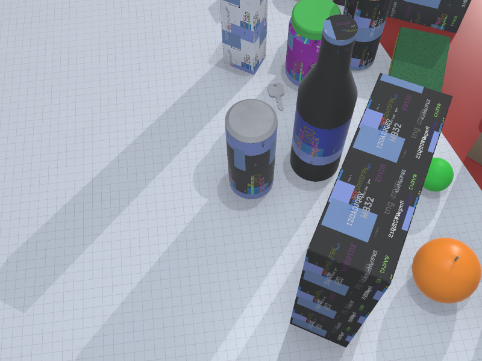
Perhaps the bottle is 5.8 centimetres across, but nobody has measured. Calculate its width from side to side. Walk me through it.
Distance from the camera ~ 56.9 cm
Edges: (297, 94), (355, 101)
Span in pixels = sqrt((355 - 297)**2 + (101 - 94)**2) = 58 px
Focal length ~ 570 px
Real span = distance from the camera * span in pixels / focal length = 56.9 * 58 / 570 = 5.8 cm
